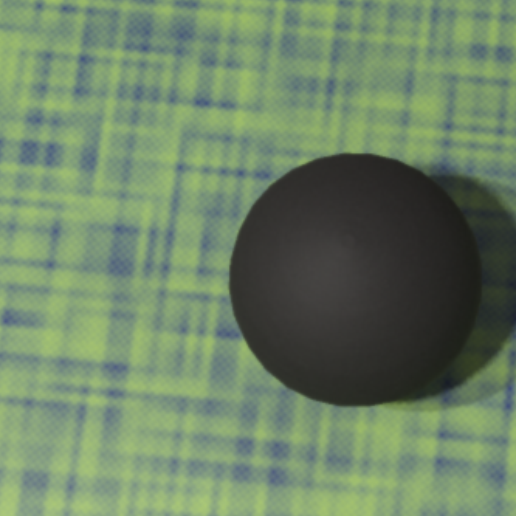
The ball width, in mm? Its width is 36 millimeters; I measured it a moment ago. 36 millimeters
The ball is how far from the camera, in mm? 228 millimeters
